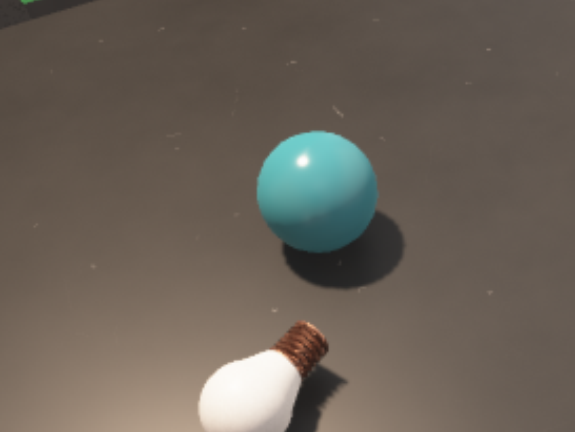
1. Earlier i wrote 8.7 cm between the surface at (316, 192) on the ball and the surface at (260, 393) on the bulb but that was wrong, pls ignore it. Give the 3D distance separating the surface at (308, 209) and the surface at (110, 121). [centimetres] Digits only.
14.6
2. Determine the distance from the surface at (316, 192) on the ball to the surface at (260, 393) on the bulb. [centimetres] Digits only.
7.2
